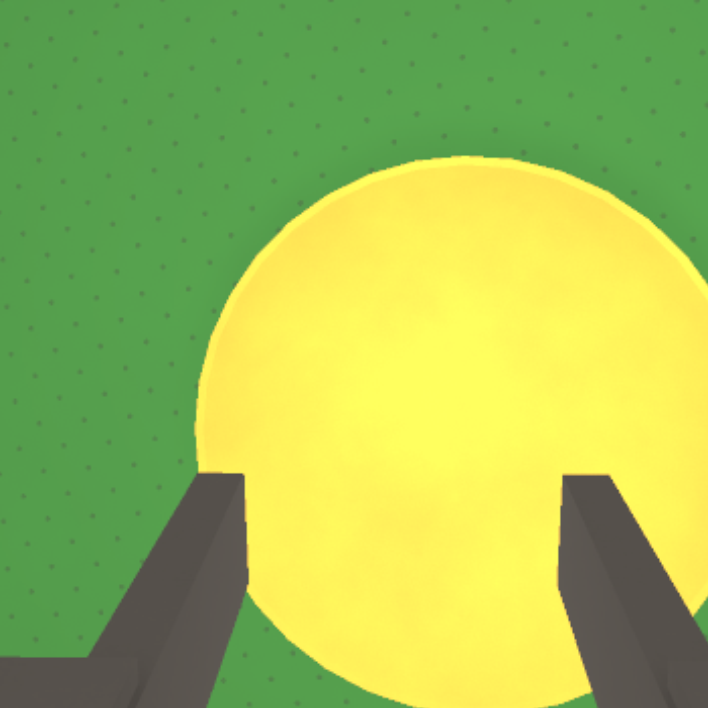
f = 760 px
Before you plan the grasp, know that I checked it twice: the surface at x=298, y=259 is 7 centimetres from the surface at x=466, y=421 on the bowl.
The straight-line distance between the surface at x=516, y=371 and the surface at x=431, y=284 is 3.6 centimetres.
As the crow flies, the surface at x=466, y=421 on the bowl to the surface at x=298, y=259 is 7 centimetres.
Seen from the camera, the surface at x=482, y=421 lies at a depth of 22.9 centimetres.
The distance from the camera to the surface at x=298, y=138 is 23.5 centimetres.
